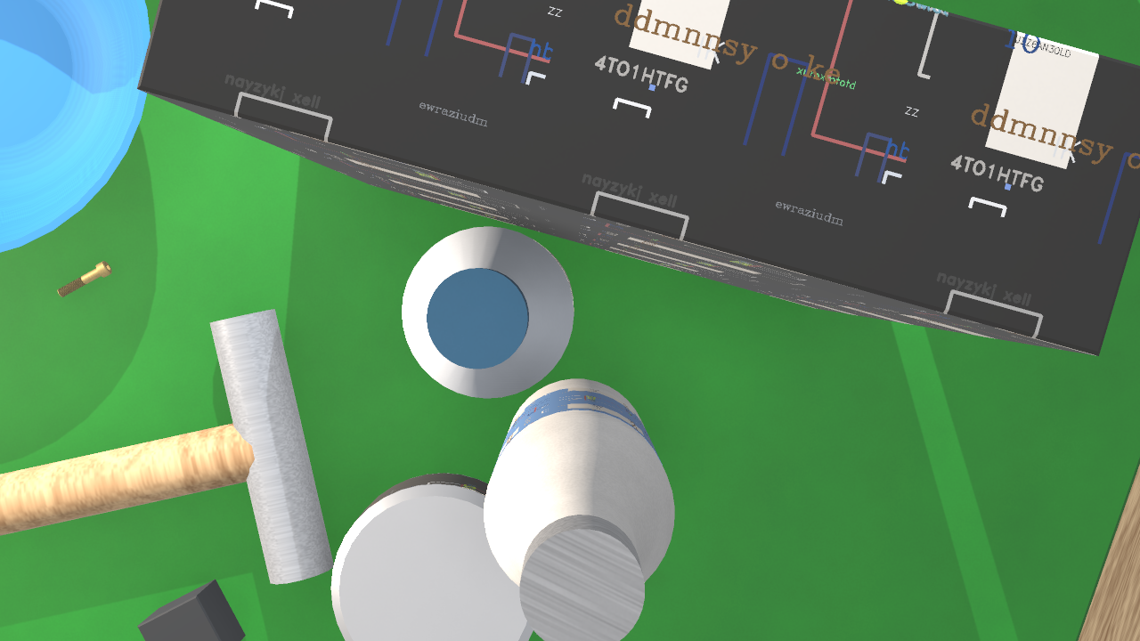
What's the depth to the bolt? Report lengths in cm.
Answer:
Estimated at 51.7 centimetres.
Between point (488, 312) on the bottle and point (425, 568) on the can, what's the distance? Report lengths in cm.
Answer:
About 16.6 centimetres apart.
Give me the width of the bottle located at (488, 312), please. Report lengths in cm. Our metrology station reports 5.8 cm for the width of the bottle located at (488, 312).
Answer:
5.8 centimetres wide.
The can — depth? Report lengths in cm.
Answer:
The camera is 50.9 centimetres from the can.
